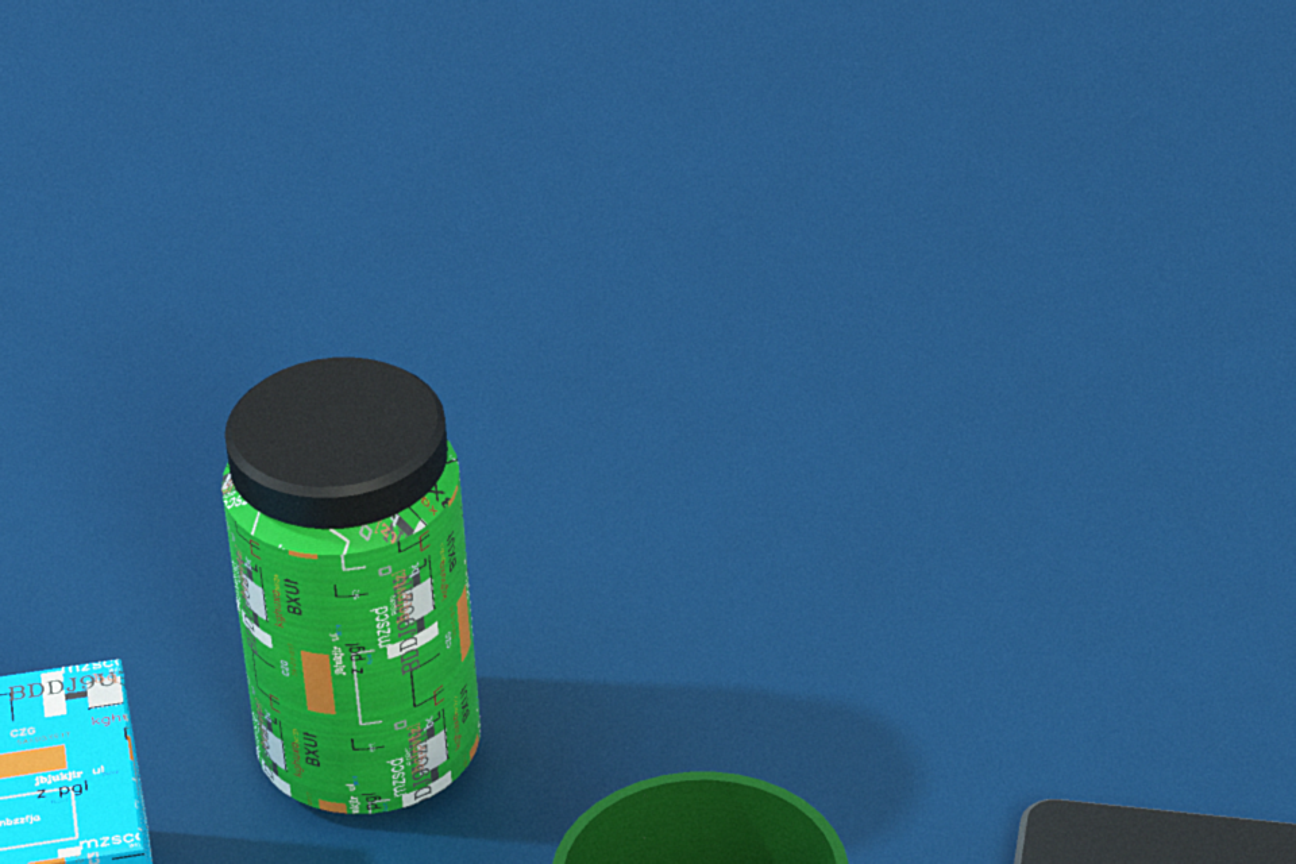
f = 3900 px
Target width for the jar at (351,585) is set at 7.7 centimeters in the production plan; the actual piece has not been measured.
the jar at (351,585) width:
6.4 centimeters
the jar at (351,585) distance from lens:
106 centimeters
